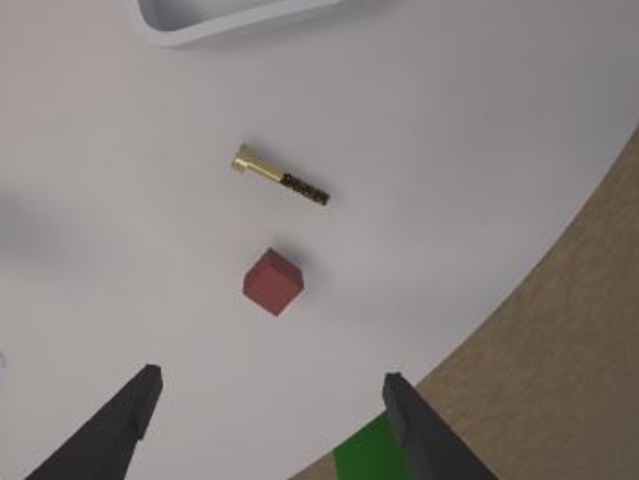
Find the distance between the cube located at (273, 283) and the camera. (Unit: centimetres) I'd estimate 22.4 cm.
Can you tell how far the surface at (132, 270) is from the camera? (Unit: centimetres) It's 23.8 cm away.
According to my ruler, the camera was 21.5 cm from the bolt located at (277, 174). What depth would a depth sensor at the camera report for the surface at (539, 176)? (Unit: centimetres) Depth: 24.7 cm.
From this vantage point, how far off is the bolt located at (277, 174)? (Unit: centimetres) The depth is 21.5 cm.
